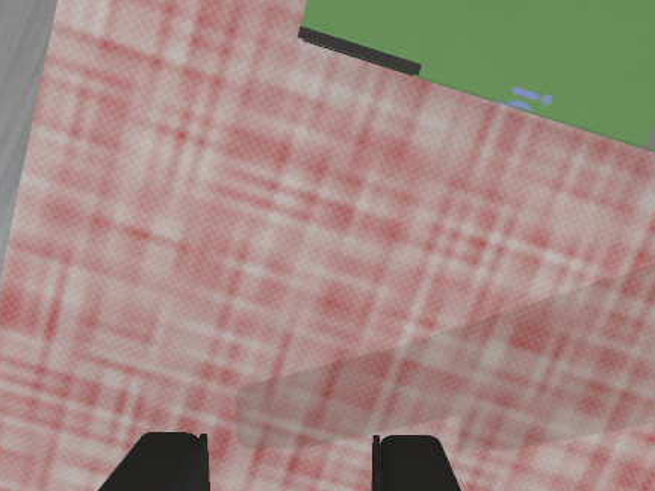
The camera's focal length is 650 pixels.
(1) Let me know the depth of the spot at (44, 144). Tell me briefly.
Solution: The spot at (44, 144) sits 10.2 cm from the camera.
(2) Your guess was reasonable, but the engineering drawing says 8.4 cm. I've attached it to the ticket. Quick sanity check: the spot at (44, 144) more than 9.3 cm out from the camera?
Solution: No.
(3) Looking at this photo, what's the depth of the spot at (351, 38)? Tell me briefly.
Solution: Measured from the camera, the spot at (351, 38) is 7.1 cm away.
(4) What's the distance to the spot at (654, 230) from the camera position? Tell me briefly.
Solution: The depth of the spot at (654, 230) is 8.4 cm.
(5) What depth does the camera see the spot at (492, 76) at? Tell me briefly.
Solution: Relative to the camera, the spot at (492, 76) sits at a depth of 7.2 cm.
